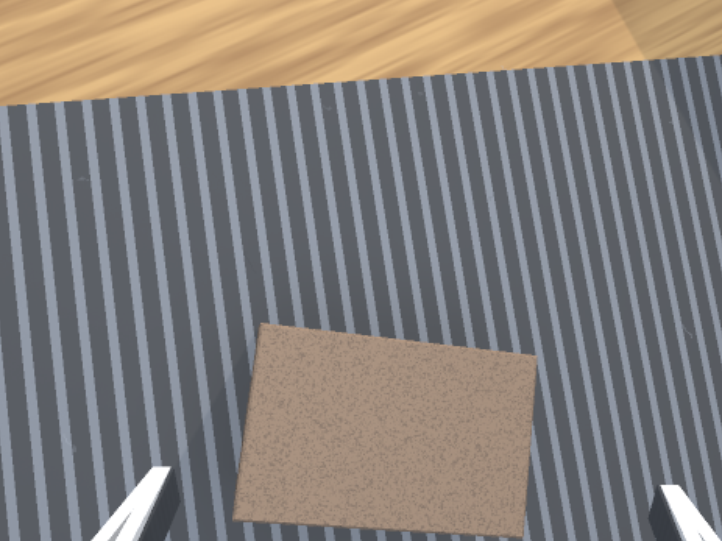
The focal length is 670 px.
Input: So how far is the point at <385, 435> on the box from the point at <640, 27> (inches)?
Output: 8.9
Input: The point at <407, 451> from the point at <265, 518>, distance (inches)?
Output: 1.9
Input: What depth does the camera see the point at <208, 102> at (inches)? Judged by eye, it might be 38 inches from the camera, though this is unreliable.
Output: 10.5
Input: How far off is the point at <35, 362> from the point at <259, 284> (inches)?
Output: 3.3
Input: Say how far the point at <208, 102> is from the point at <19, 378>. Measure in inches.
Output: 4.8
